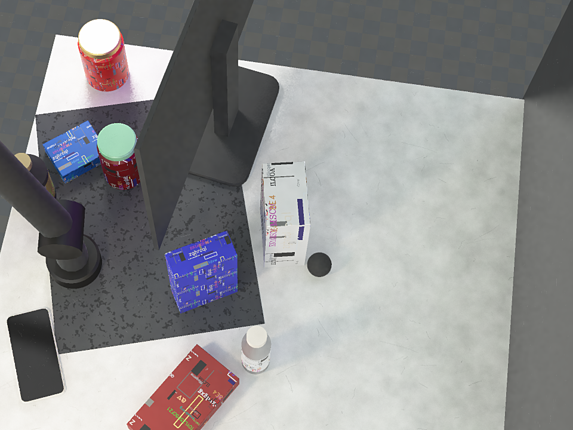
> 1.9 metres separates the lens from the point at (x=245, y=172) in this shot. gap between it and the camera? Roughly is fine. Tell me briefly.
The camera sees the point at (x=245, y=172) at a depth of 1.9 metres.
